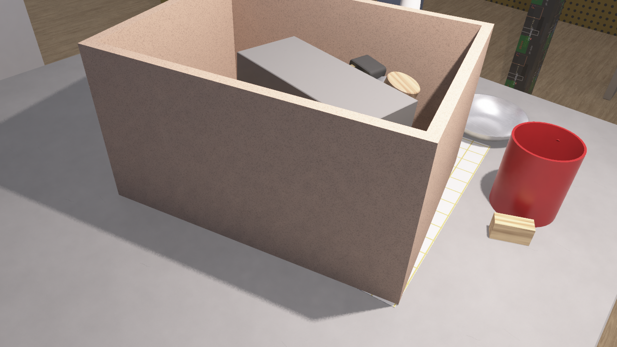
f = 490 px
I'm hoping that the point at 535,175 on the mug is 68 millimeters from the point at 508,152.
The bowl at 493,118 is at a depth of 856 millimeters.
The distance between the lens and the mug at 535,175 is 605 millimeters.
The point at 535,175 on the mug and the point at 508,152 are 46 millimeters apart.
